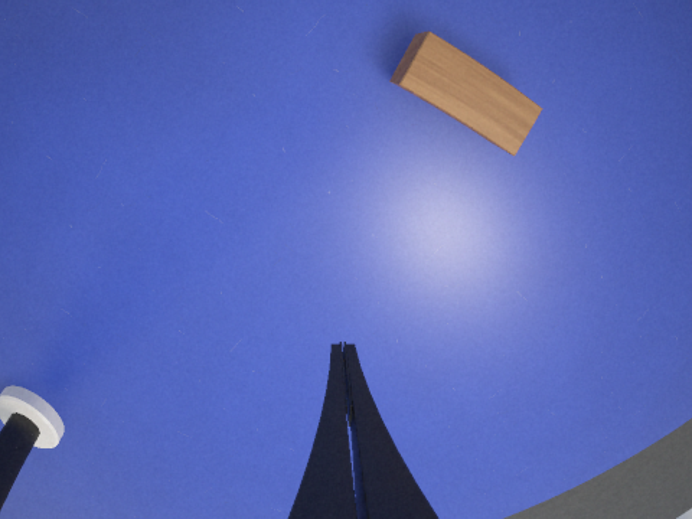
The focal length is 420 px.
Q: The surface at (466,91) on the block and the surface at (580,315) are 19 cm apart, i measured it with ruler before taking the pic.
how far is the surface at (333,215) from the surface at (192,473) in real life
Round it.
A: 28 cm
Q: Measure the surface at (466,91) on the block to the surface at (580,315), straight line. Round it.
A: 19 cm
